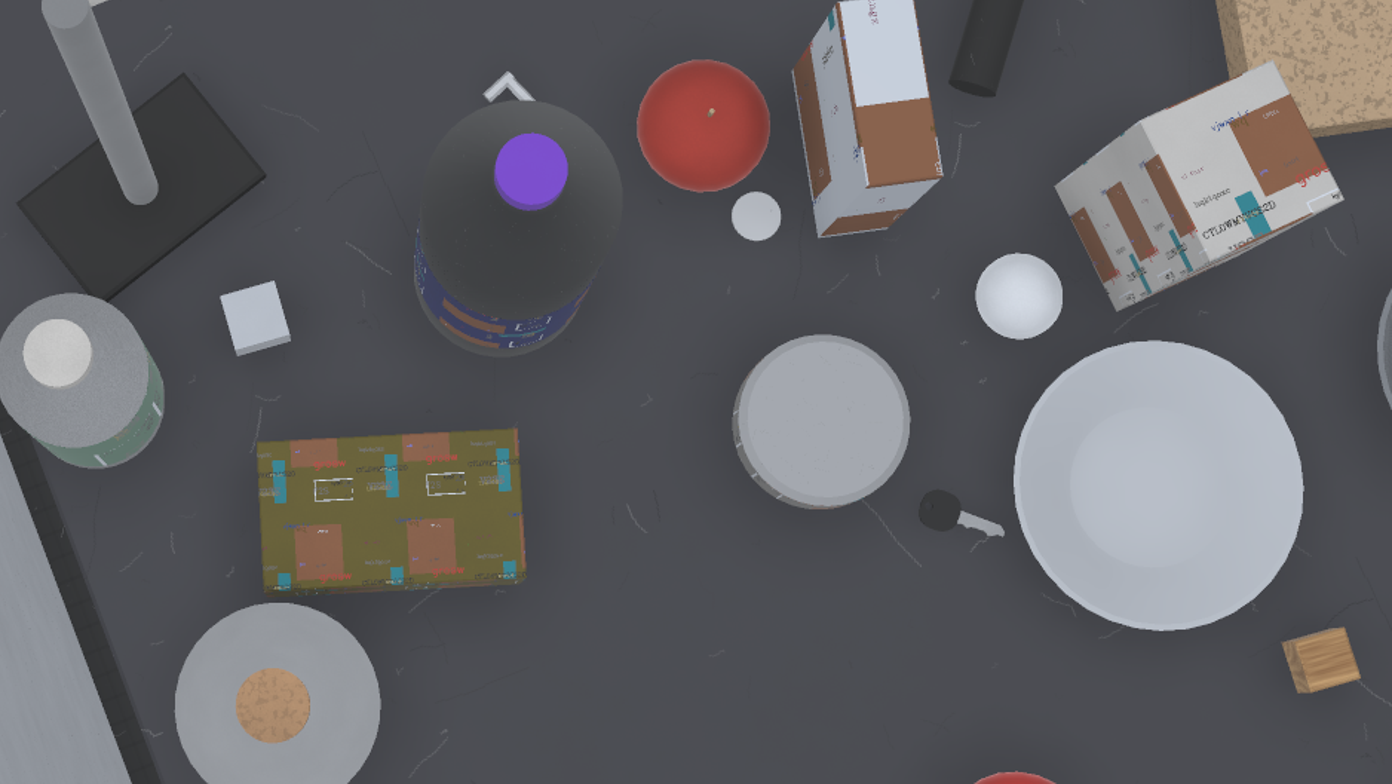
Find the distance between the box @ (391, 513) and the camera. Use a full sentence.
Along the camera's viewing axis, the box @ (391, 513) is 1.56 m out.

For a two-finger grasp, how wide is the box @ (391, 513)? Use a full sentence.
The box @ (391, 513) measures 0.07 m across.

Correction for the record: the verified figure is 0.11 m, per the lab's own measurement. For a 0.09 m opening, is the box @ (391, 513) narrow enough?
nope

